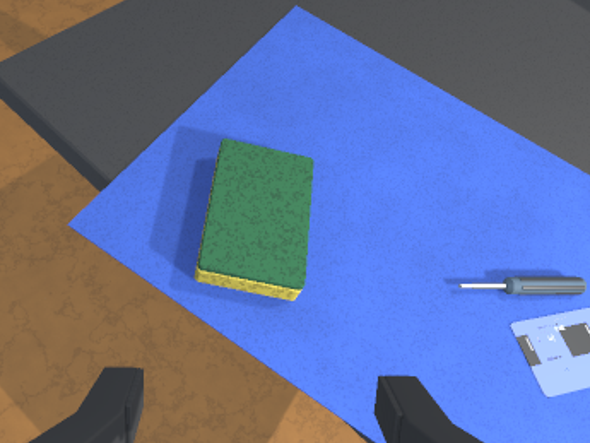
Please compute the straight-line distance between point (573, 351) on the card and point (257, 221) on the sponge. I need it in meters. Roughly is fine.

0.25 meters

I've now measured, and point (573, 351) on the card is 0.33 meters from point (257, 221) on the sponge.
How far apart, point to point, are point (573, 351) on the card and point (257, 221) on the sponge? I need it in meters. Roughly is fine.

0.33 meters

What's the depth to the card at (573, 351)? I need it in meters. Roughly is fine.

0.56 meters

